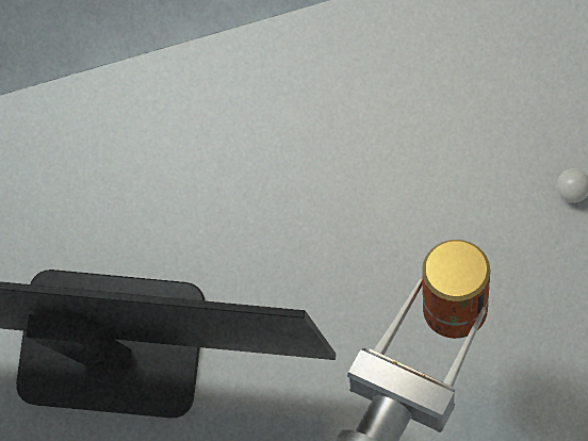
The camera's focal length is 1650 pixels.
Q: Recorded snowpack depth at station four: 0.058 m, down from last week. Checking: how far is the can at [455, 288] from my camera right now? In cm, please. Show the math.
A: Real size ≈ 7.0 cm
Edge pixels: (423, 289), (488, 289)
Apparent size = 488 - 423 = 65 px
Distance = focal length × real size / apparent size = 1650 × 7.0 / 65 = 177.7 cm
